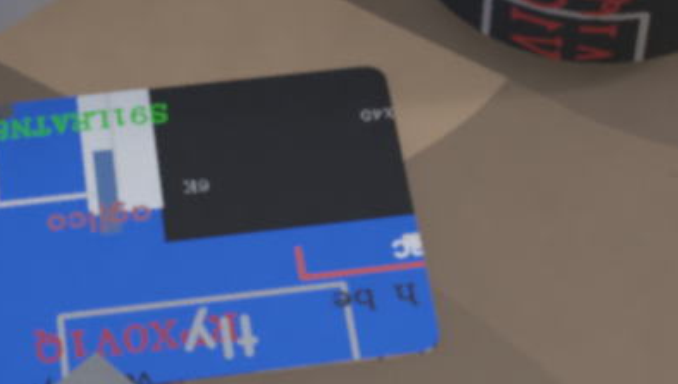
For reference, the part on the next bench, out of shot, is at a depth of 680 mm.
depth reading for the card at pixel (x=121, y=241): 373 mm
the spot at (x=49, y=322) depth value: 364 mm
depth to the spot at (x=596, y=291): 369 mm
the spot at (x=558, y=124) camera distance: 388 mm
